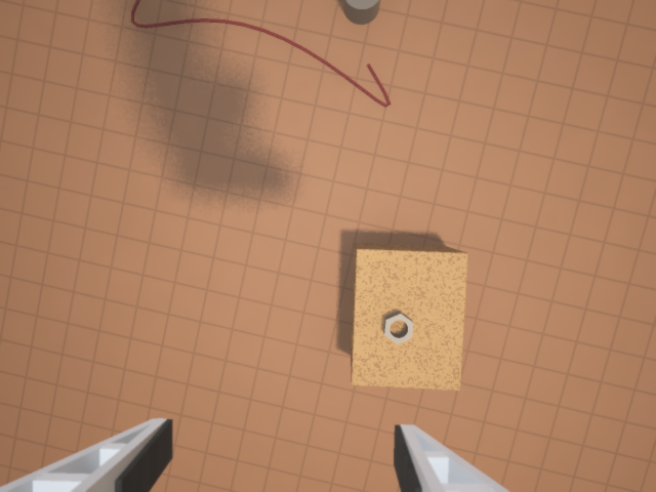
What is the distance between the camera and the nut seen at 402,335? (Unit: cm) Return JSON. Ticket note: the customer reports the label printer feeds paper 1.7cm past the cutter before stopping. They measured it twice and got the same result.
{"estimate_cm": 40.6}
